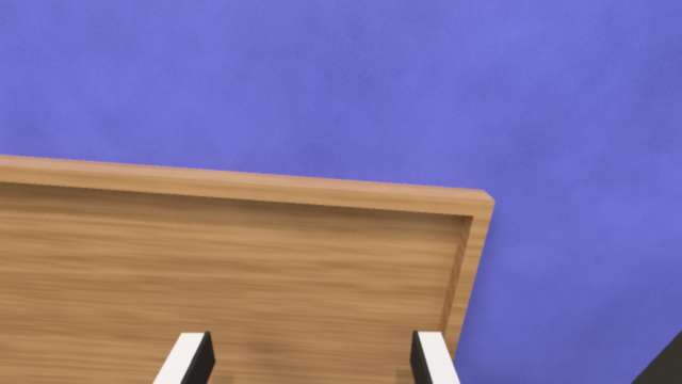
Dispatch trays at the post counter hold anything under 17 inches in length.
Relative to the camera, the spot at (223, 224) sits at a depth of 5.4 inches.
